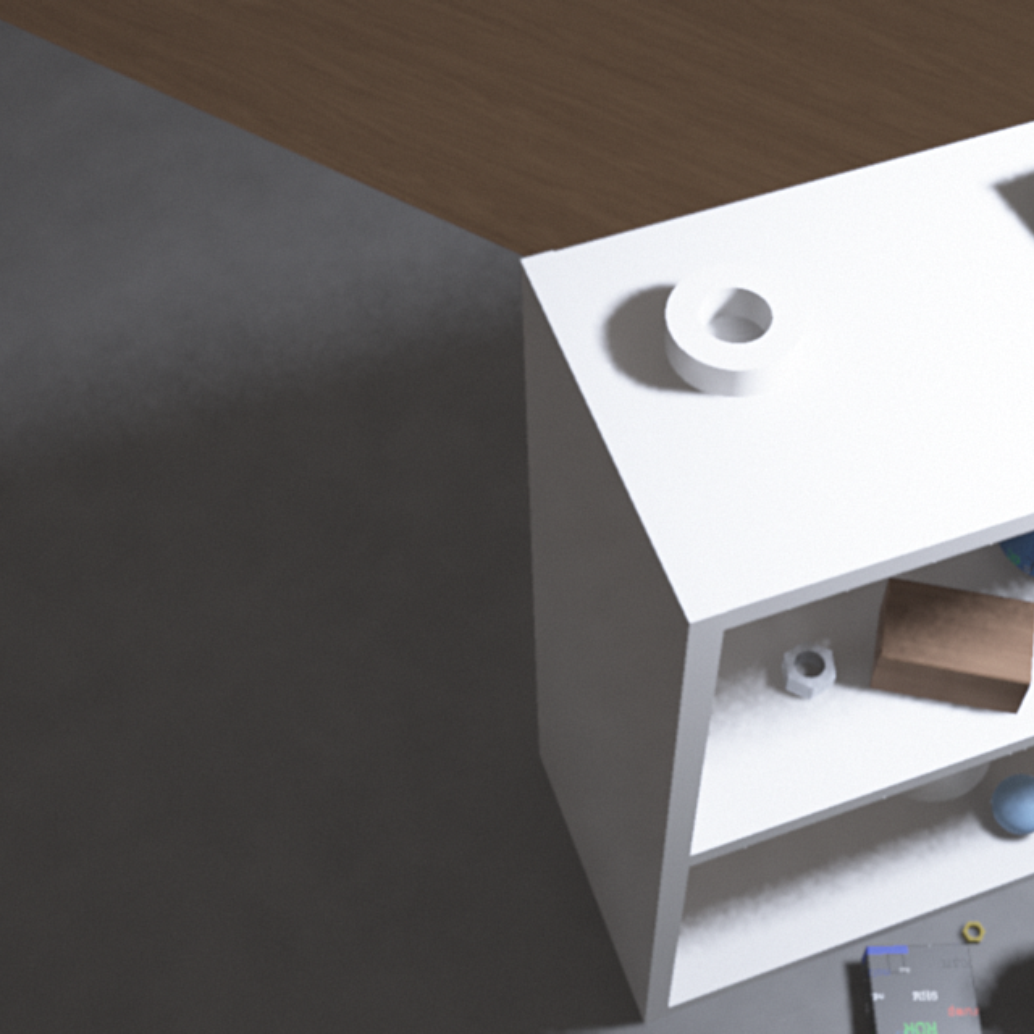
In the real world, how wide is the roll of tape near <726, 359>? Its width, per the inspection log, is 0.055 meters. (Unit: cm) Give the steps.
True span ≈ 5.5 cm (as stated)
No estimate is needed, so the answer is 5.5 cm.
